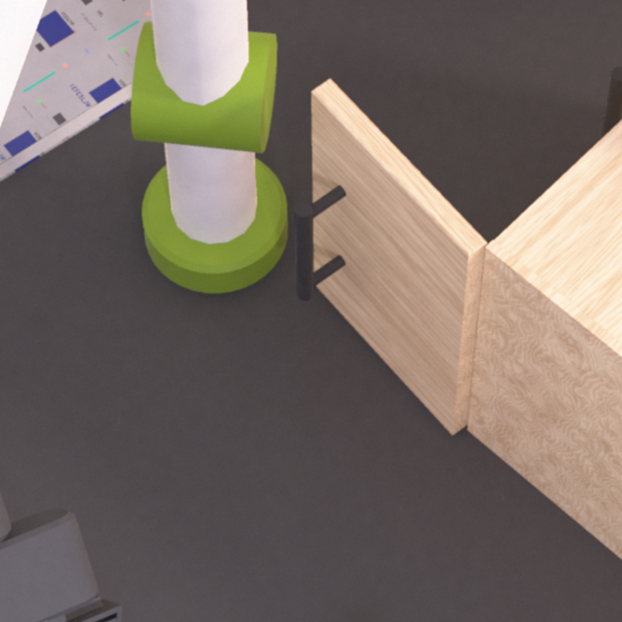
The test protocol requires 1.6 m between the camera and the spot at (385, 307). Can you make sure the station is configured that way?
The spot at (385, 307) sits 1.69 m from the camera.
